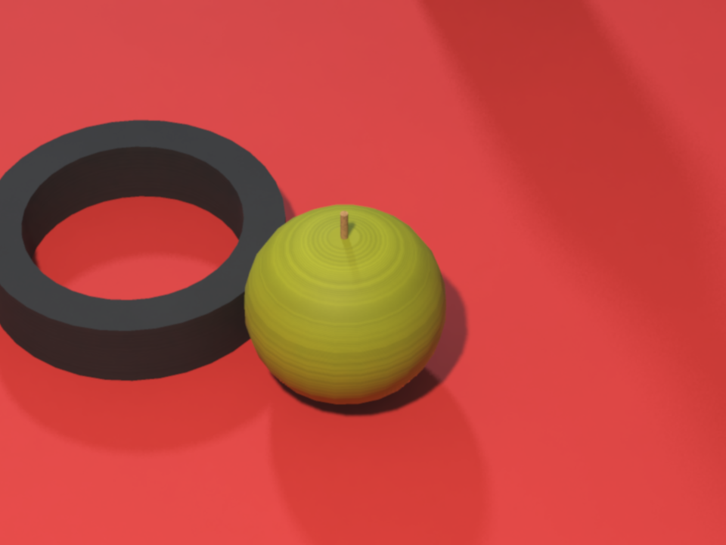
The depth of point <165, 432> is 81.9 cm.
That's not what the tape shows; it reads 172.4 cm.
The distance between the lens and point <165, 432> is 172.4 cm.
